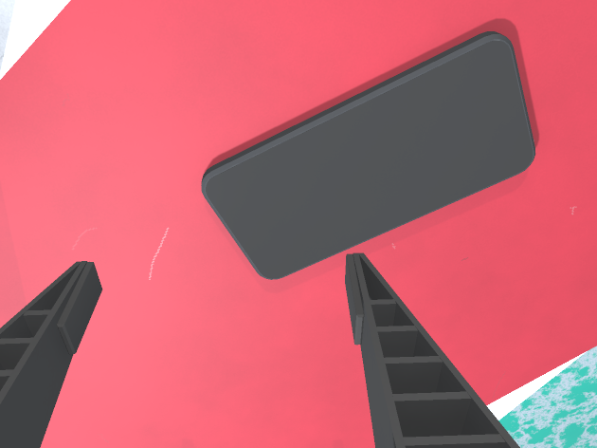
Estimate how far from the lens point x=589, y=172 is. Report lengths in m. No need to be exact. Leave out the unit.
0.25
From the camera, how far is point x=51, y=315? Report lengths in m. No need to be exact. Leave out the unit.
0.12
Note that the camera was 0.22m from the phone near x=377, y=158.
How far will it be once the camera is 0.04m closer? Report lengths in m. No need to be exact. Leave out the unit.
0.18
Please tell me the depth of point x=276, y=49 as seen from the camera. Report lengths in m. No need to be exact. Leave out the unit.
0.2
